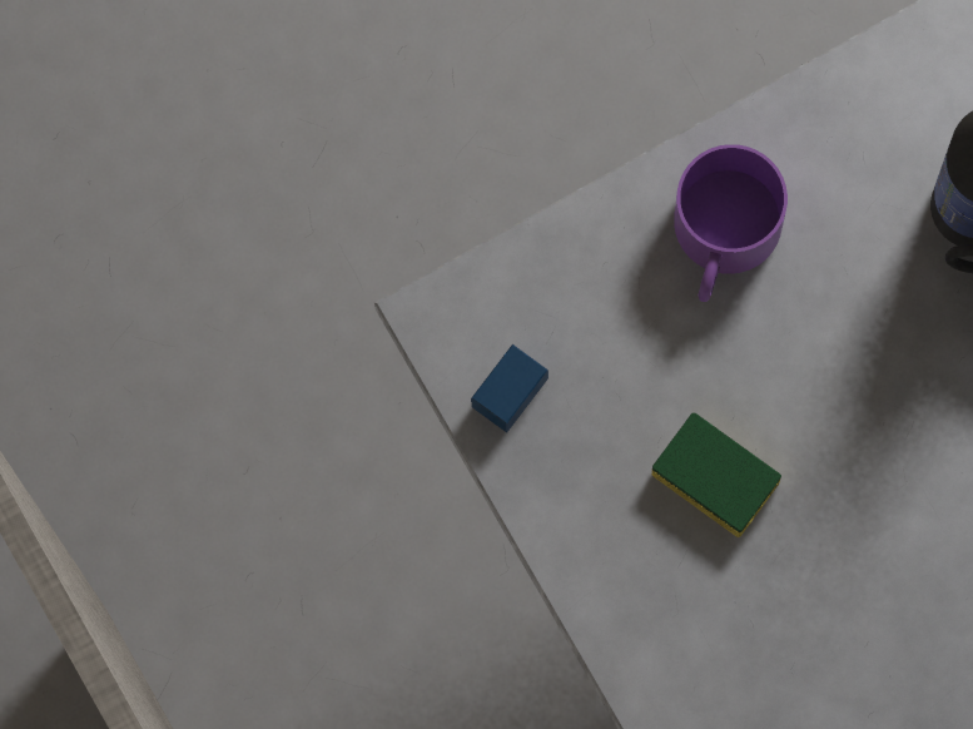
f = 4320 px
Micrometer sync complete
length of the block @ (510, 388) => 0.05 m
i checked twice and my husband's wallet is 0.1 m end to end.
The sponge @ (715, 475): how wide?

approx. 0.05 m

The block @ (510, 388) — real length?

0.05 m

